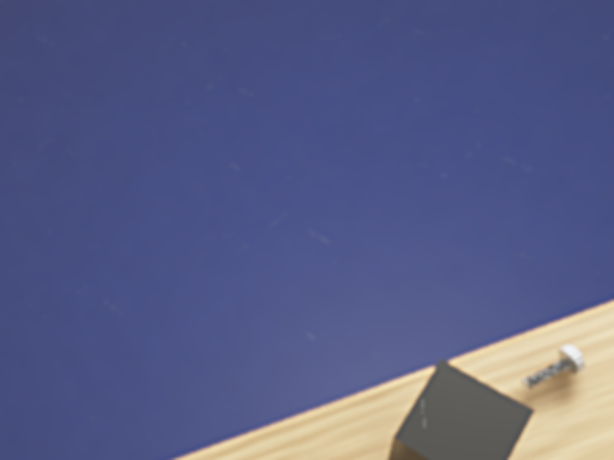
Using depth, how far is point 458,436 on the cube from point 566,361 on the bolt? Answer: 2.3 inches
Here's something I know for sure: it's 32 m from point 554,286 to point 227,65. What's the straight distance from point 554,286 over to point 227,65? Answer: It looks closer to 32.1 inches, so I'd double-check that 32 m.
